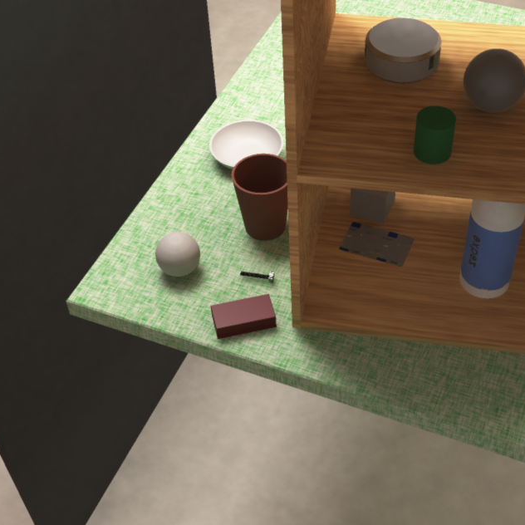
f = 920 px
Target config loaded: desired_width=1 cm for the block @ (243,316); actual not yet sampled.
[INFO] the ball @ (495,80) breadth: 6.5 cm
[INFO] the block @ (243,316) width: 4.3 cm
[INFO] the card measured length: 8.4 cm
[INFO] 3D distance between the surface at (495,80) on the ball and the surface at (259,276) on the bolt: 38.9 cm
